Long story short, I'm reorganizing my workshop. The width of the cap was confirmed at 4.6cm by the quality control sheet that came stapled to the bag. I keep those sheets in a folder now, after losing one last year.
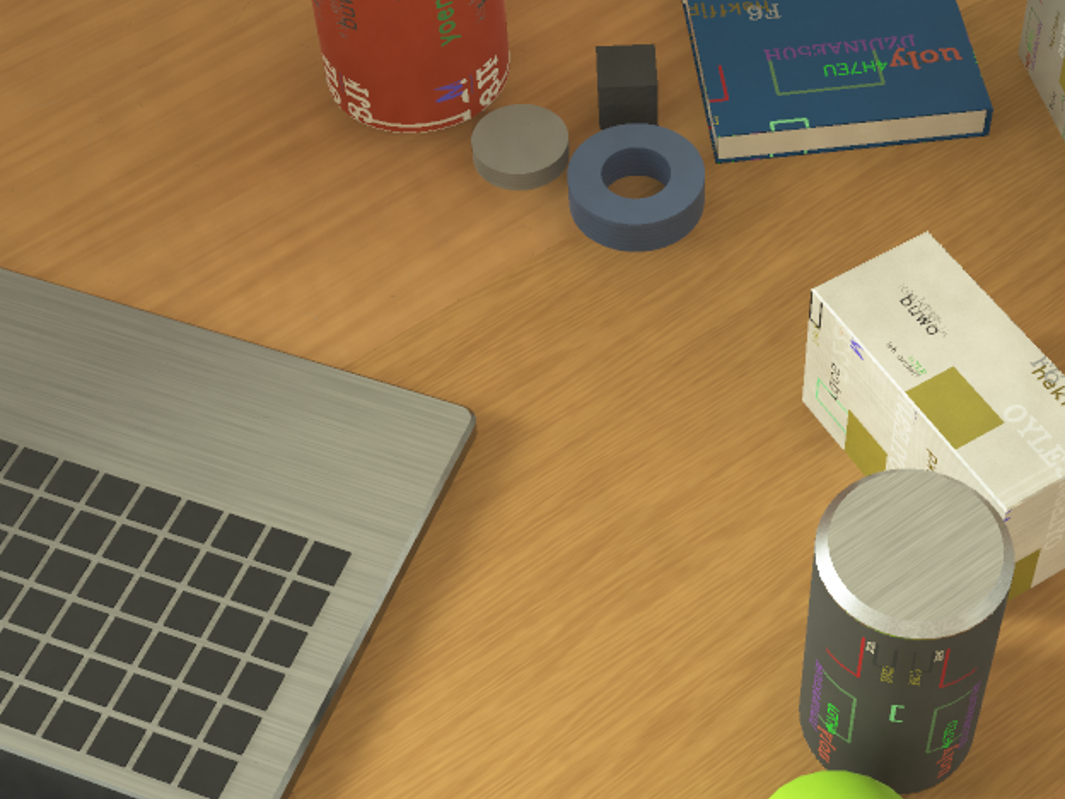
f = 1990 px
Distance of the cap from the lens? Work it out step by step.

True span ≈ 4.6 cm, as given
Edges: (471, 147), (567, 147)
Span in pixels = 567 - 471 = 96 px
Distance = focal length × true span / span in pixels = 1990 × 4.6 / 96 = 95.4 cm
